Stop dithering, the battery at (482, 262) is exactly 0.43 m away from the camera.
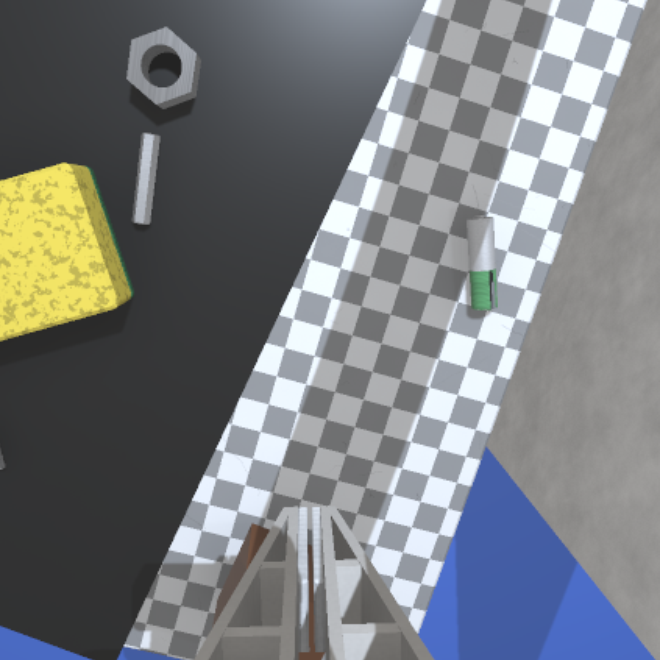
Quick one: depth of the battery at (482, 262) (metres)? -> 0.43 m
